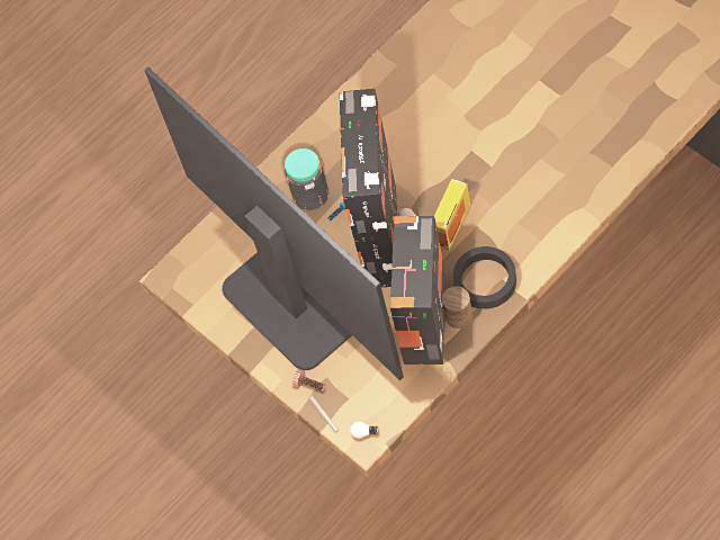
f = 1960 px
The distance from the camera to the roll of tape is 3.1 m.
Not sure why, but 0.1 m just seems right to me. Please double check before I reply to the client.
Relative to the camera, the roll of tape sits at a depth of 3.1 m.
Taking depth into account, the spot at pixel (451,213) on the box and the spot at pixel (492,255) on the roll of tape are 0.1 m apart.
